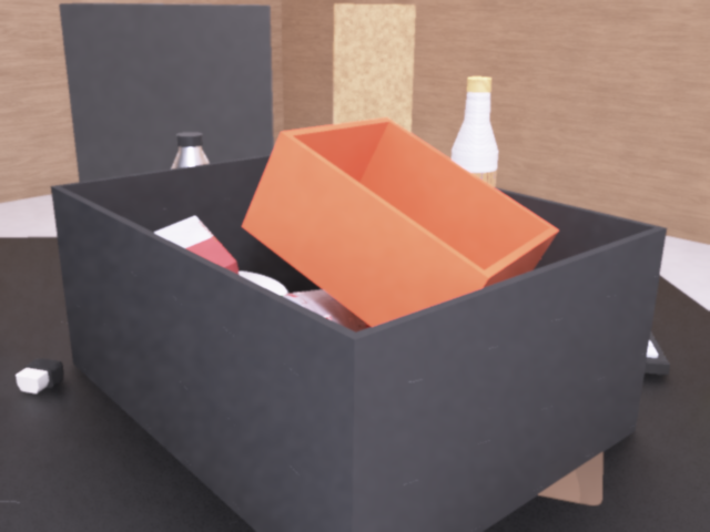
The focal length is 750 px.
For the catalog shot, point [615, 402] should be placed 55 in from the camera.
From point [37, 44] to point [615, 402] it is 140.9 in.
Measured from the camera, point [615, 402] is 22.2 in away.
